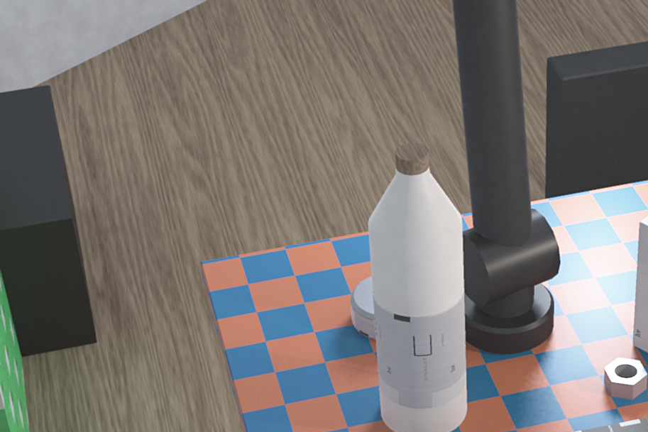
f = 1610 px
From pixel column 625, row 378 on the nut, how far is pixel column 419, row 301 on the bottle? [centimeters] 28 centimeters
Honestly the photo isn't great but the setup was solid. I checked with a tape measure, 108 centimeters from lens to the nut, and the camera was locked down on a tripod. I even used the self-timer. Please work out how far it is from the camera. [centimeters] 108 centimeters
